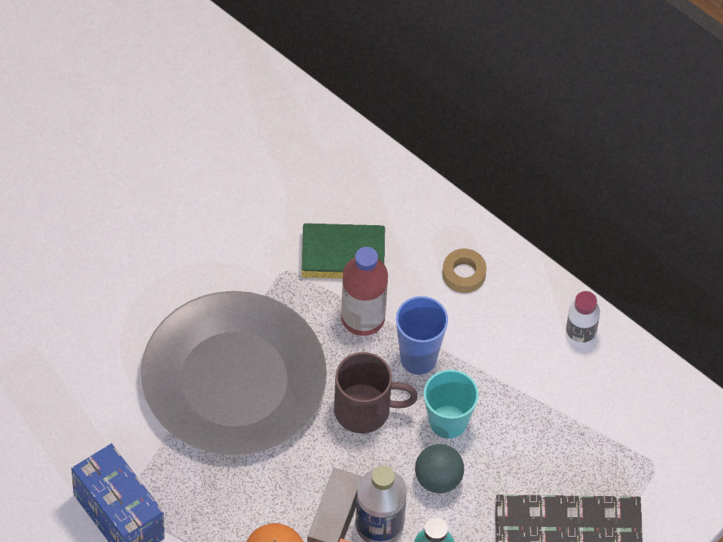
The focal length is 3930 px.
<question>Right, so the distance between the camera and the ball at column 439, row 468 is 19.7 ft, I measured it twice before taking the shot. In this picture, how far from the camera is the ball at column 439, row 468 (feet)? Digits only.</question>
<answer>19.7</answer>
